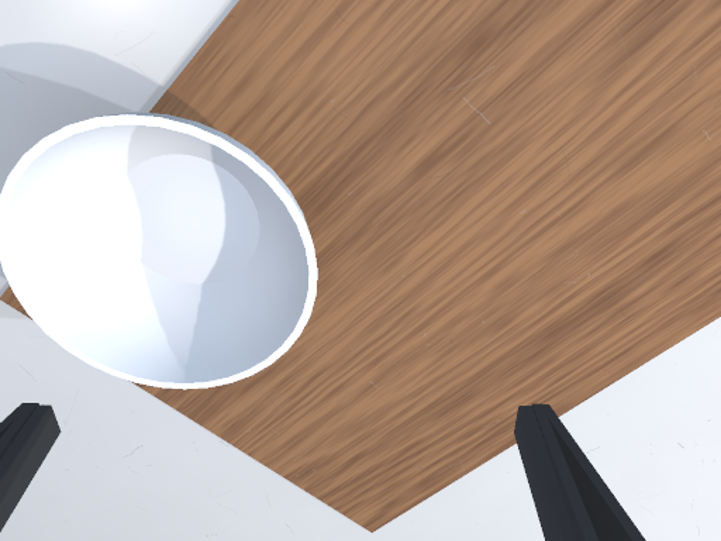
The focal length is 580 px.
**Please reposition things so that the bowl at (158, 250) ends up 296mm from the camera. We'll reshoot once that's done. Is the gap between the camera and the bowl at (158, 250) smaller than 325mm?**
yes

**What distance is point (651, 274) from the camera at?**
roughly 249mm

